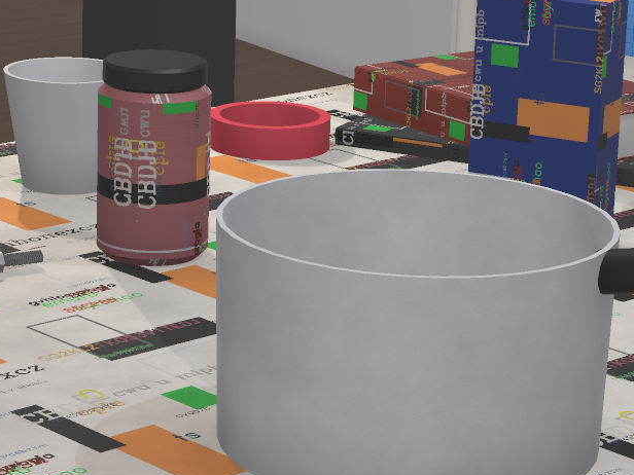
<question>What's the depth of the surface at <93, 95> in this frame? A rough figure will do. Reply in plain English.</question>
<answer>Estimated at 64 inches.</answer>
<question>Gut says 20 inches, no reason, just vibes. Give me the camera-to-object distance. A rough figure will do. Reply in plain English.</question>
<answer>It's roughly 64 inches from the lens.</answer>
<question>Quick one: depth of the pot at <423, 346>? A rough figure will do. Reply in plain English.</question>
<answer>Close to 43 inches.</answer>
